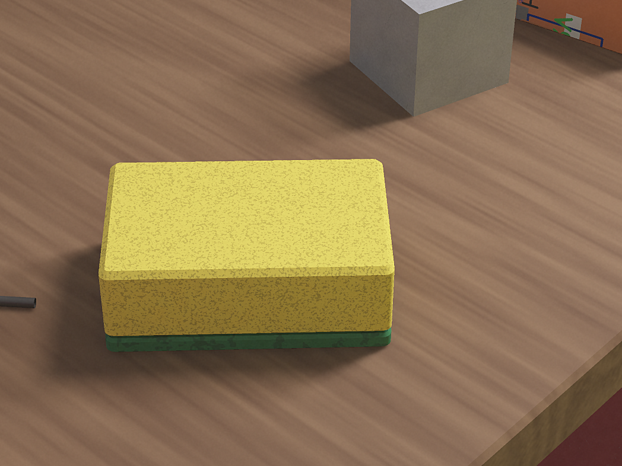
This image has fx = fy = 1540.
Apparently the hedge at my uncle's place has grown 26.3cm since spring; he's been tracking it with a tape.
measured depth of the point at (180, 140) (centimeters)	58.9
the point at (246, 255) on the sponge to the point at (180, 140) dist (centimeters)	11.7
